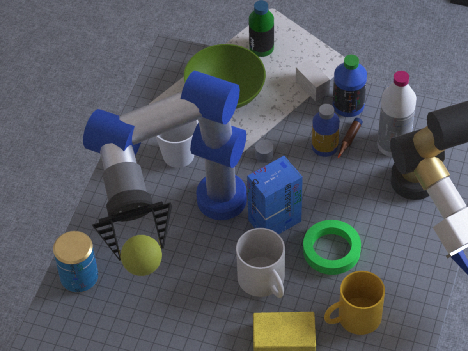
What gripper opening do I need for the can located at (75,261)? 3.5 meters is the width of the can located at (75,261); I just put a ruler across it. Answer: It looks closer to 0.07 meters, so I'd double-check that 3.5 meters.
